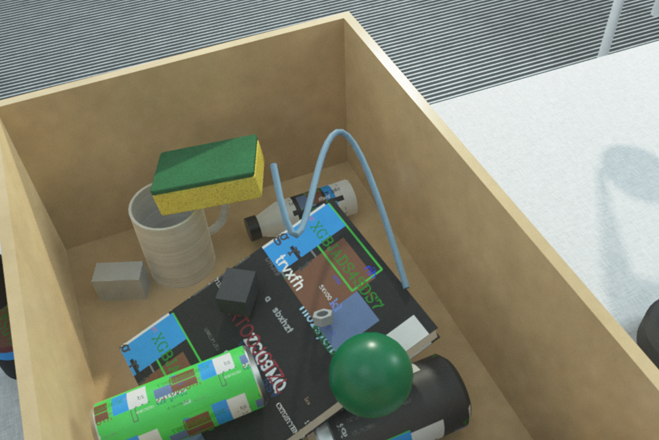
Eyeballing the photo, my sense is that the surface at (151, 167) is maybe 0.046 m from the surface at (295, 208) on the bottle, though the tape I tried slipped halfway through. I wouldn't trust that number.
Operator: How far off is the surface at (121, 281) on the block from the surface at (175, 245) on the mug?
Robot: ~0.078 m
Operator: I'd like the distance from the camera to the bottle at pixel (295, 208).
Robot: ~0.813 m
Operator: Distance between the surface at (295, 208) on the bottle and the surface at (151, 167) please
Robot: ~0.177 m
